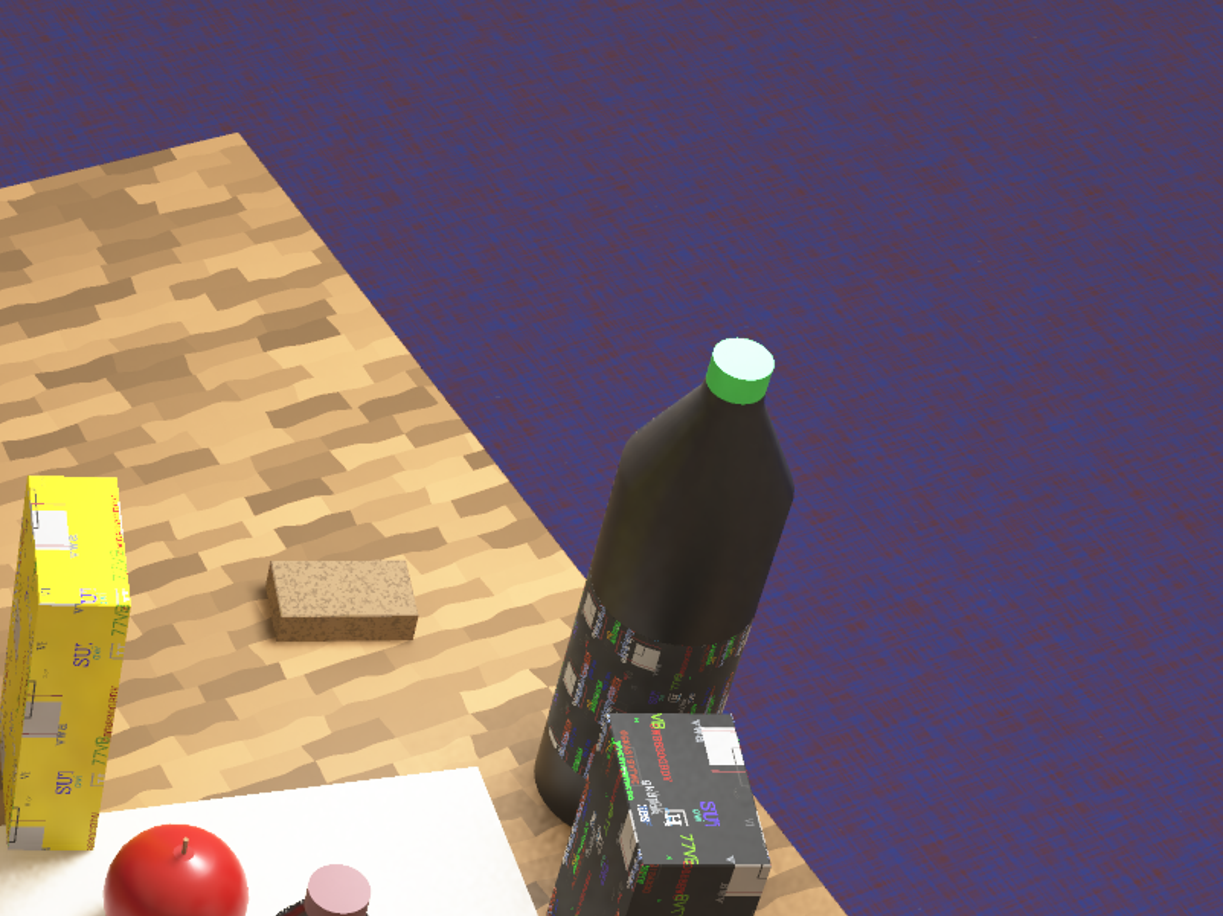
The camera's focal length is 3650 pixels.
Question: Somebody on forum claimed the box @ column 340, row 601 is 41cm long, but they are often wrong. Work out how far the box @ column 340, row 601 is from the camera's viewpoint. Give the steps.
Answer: True size ≈ 8.1 cm
Edges: (269, 601), (414, 601)
Size in the image = 414 − 269 = 145 px
Depth = focal length × true size ÷ size in the image = 3650 × 8.1 ÷ 145 = 203.9 cm
